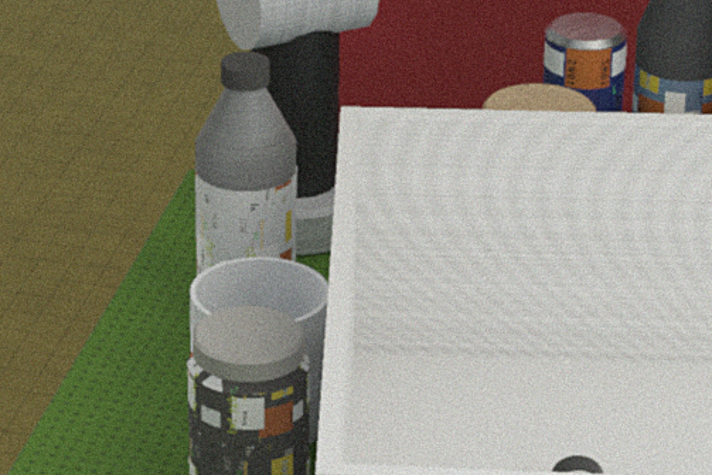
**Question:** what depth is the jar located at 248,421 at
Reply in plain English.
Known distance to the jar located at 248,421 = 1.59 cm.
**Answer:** I think there's been a mix-up: it looks like 1.59m, not 1.59 cm.

